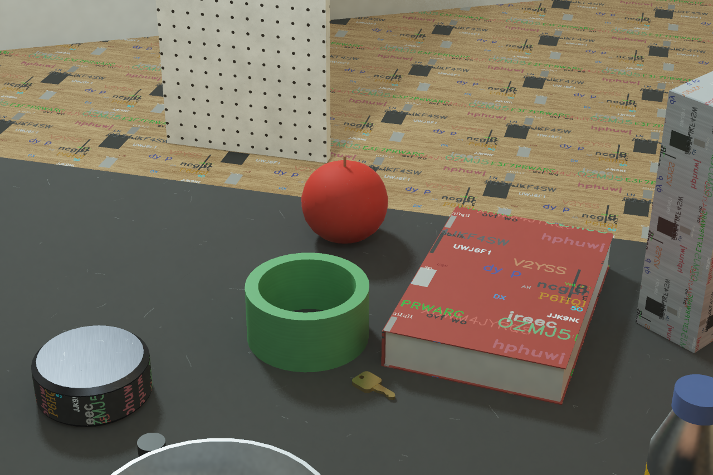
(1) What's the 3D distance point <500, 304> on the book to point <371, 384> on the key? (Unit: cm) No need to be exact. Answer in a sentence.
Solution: Point <500, 304> on the book and point <371, 384> on the key are 12 cm apart.
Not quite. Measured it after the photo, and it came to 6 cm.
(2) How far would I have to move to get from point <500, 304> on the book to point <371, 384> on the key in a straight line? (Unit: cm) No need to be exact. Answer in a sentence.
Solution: Between point <500, 304> on the book and point <371, 384> on the key, the distance is 6 cm.
